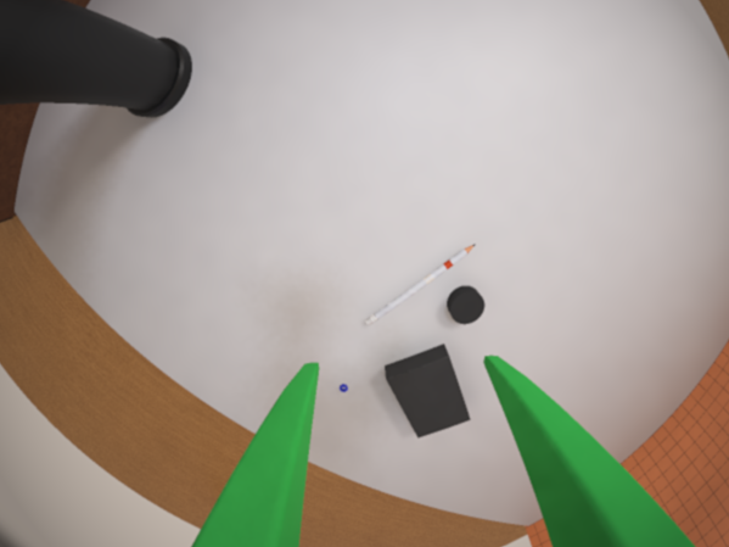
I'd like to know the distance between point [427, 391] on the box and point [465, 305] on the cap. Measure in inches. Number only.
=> 4.5
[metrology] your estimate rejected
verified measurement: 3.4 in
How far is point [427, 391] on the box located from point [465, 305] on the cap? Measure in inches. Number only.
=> 3.4
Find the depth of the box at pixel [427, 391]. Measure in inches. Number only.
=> 9.9
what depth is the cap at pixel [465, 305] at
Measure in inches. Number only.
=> 9.1
